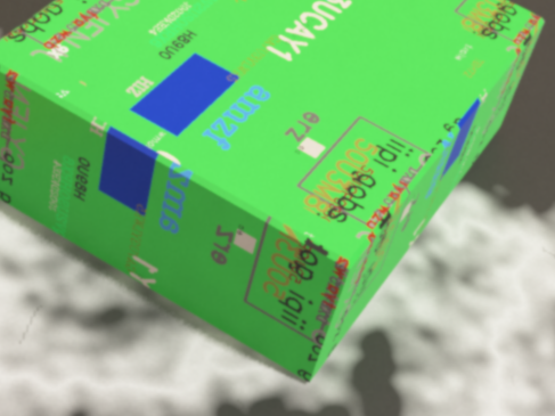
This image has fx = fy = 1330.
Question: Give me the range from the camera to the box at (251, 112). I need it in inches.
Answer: 8.4in

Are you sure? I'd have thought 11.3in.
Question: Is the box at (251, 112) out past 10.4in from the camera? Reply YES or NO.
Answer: NO

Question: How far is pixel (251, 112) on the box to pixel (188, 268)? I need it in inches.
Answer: 1.1in

